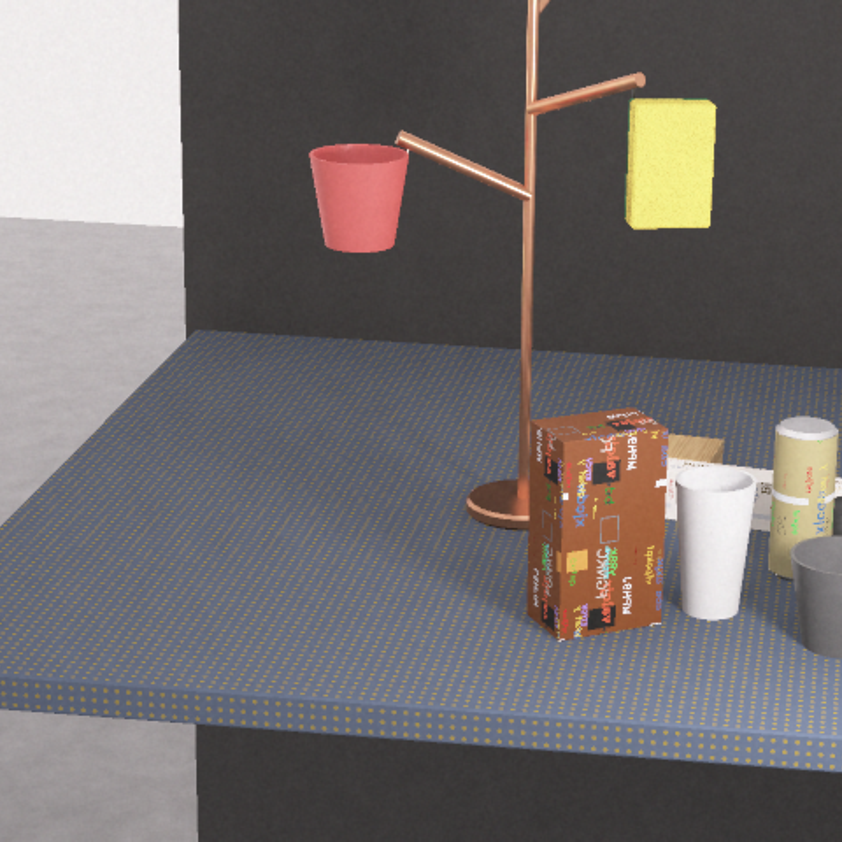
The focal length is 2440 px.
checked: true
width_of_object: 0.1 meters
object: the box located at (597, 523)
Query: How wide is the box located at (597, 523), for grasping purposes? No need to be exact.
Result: 0.1 meters.
